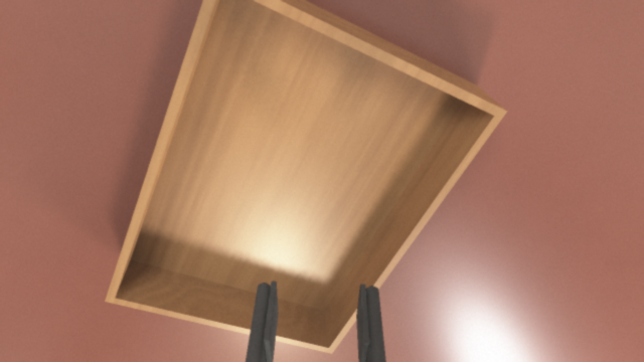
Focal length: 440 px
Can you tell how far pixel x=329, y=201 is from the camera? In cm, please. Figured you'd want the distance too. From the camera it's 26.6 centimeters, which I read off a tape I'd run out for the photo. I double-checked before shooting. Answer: It's 26.6 centimeters away.
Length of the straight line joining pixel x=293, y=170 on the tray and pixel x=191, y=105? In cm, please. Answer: 6.6 centimeters
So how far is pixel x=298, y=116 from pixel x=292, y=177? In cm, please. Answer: I get 3.9 centimeters.
